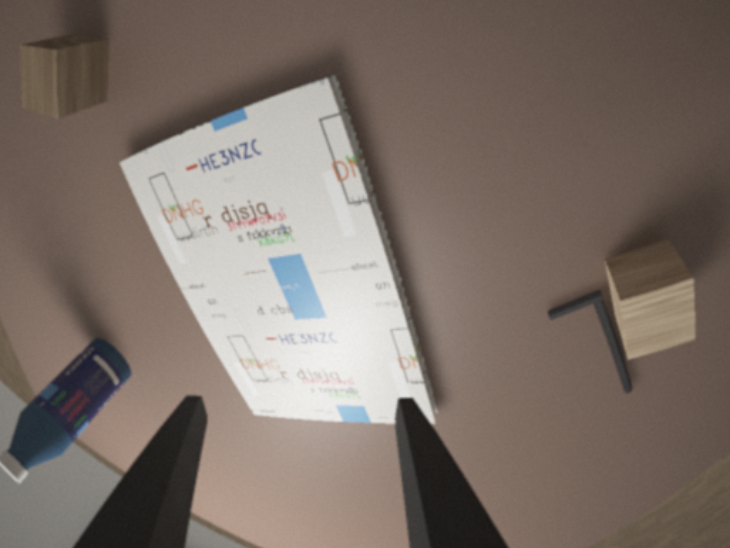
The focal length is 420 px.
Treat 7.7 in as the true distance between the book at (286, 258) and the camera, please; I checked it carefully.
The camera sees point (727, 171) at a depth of 4.9 in.
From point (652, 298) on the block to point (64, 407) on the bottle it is 14.5 in.
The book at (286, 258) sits 7.7 in from the camera.
